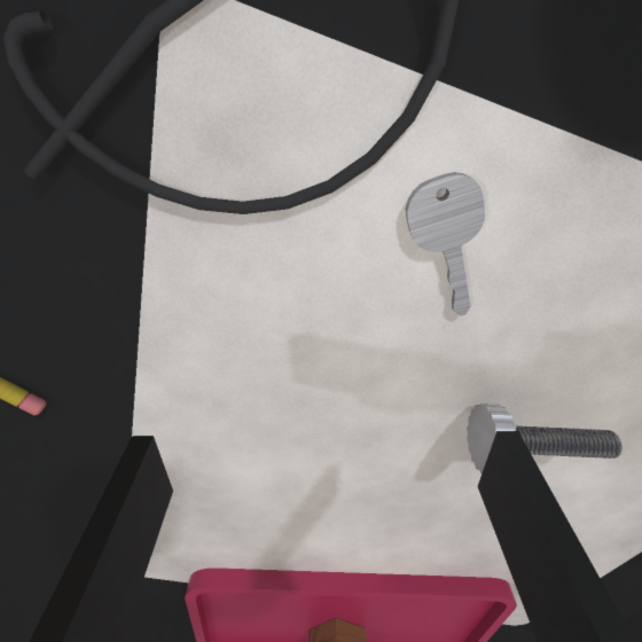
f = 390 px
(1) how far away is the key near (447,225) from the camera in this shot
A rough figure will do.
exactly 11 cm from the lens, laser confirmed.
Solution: Along the camera's viewing axis, the key near (447,225) is 11 cm out.
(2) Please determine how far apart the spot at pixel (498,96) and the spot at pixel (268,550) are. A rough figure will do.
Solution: Between the spot at pixel (498,96) and the spot at pixel (268,550), the distance is 24 cm.
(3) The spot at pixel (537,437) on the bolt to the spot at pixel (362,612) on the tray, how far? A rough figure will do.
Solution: In the real scene, the spot at pixel (537,437) on the bolt and the spot at pixel (362,612) on the tray are separated by 20 cm, point to point.
